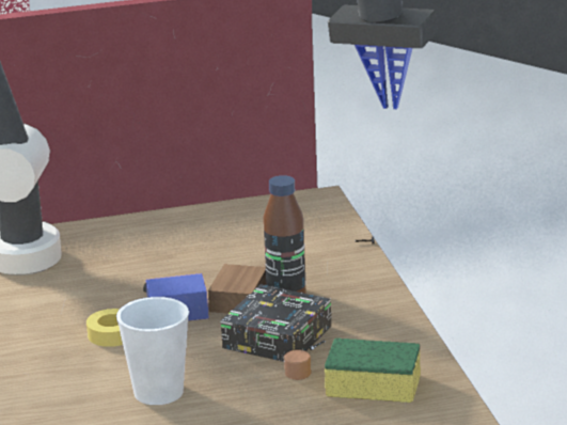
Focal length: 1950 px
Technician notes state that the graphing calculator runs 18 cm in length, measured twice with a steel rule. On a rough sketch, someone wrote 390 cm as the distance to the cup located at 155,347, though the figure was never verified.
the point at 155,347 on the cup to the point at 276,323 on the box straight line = 18 cm
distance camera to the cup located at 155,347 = 208 cm
